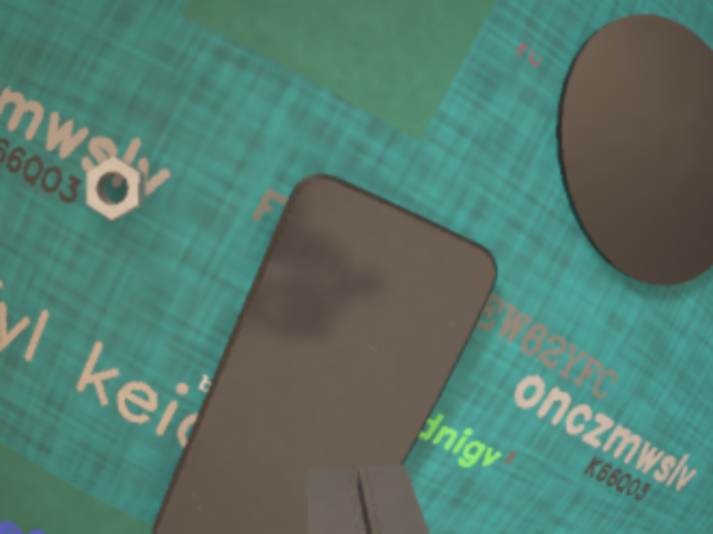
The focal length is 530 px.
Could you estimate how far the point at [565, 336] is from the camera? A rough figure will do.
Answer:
roughly 0.18 meters
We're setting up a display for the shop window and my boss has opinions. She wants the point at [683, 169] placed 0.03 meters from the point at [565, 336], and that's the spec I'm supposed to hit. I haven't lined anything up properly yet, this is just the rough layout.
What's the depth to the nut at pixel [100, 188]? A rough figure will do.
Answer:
roughly 0.14 meters
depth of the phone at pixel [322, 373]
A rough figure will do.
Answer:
roughly 0.16 meters
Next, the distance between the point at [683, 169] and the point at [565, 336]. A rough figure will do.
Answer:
roughly 0.08 meters
